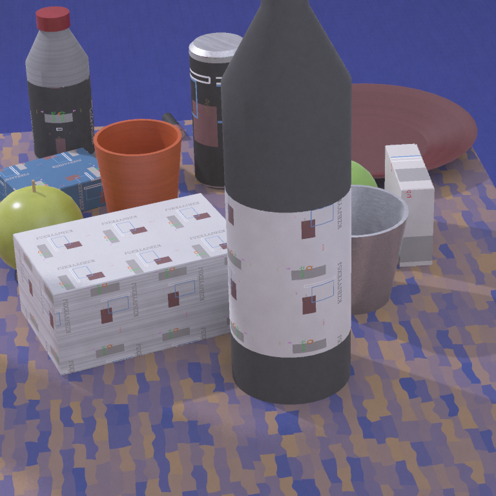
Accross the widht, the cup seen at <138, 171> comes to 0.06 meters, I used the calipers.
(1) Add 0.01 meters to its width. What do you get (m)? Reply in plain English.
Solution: It works out to 0.07 meters.
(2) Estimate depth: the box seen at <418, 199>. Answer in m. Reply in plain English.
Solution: That's 1.16 meters.
